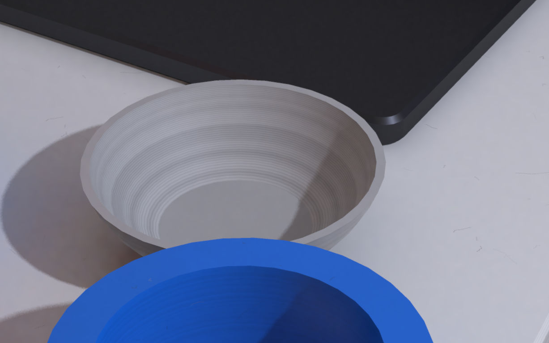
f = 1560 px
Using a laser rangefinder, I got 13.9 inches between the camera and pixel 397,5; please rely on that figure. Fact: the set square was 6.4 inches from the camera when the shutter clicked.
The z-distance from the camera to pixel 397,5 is 13.9 inches.
